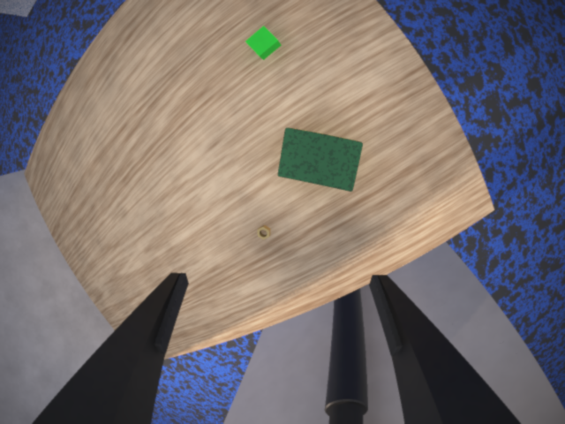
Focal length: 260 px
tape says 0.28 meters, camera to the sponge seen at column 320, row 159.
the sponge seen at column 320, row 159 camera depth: 0.28 meters
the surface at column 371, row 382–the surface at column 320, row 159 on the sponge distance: 0.553 meters
